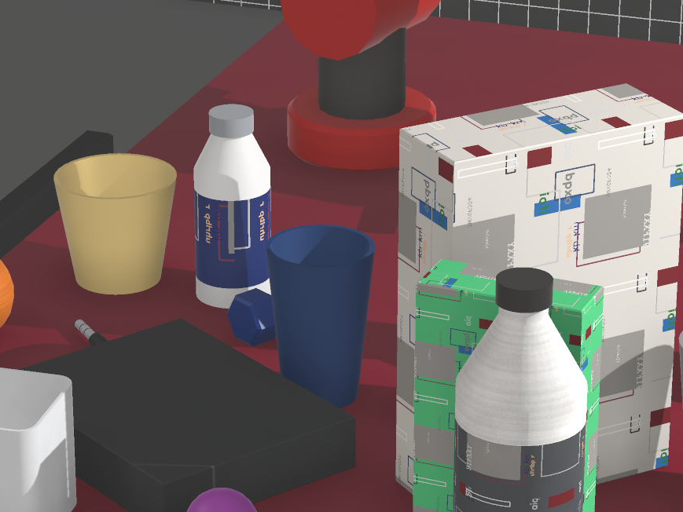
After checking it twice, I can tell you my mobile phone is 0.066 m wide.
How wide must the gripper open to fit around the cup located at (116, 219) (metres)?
0.07 m
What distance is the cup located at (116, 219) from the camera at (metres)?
1.99 m
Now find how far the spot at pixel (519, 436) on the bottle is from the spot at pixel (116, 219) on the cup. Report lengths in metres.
0.52 m
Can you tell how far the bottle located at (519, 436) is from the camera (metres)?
1.54 m
